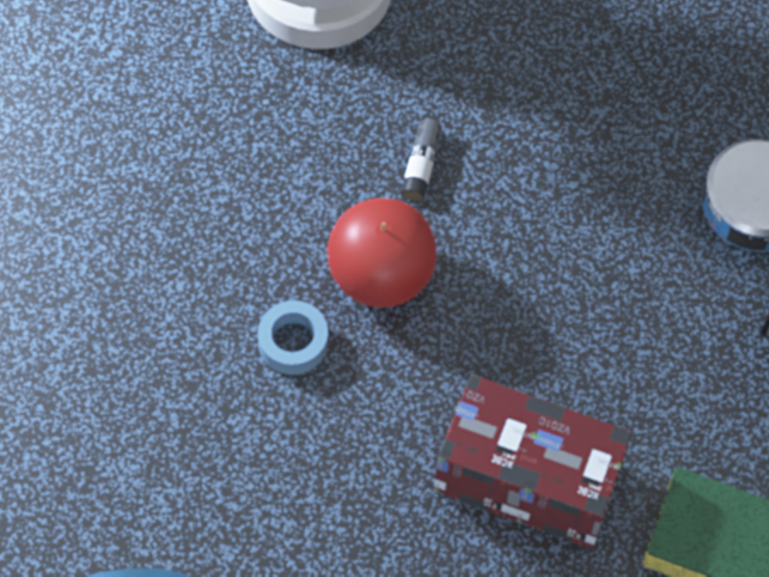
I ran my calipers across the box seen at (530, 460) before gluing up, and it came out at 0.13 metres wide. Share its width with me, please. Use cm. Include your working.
Actual span = 13.0 cm (as stated)
Answer: 13.0 cm
